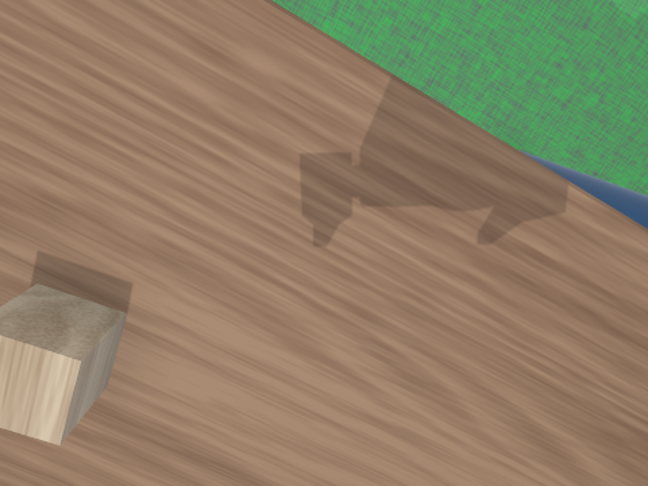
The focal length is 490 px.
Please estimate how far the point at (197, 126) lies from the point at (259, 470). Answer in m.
approx. 0.21 m
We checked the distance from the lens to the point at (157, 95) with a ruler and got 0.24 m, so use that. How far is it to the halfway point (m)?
0.12 m
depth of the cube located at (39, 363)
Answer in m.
approx. 0.23 m
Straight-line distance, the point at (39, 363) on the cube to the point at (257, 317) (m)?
approx. 0.1 m
